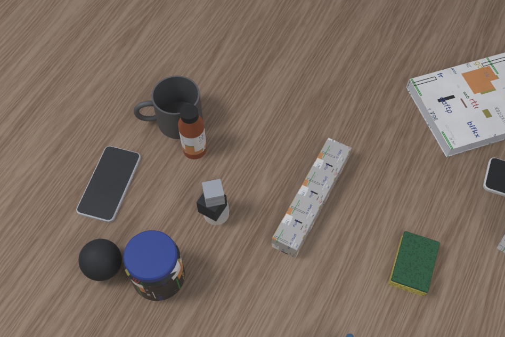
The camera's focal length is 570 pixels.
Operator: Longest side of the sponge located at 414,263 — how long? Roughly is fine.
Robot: Approximately 0.09 metres
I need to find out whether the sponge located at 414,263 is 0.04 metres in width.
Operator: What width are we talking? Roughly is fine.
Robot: Approximately 0.06 metres
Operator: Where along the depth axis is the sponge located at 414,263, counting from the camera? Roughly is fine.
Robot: Approximately 0.91 metres
